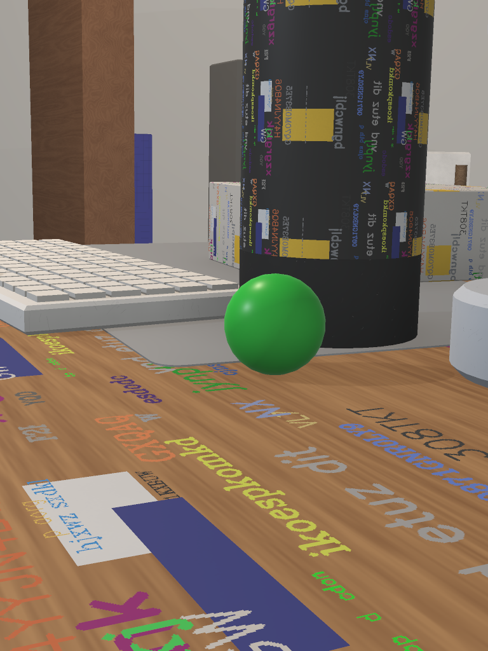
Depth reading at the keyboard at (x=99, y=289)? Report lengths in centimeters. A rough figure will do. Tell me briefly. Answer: 46 cm or so.
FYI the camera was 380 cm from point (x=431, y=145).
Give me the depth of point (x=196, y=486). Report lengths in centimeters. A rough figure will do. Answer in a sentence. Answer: The camera is 24 cm from point (x=196, y=486).
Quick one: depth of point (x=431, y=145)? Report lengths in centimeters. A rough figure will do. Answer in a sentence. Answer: It's 380 cm away.
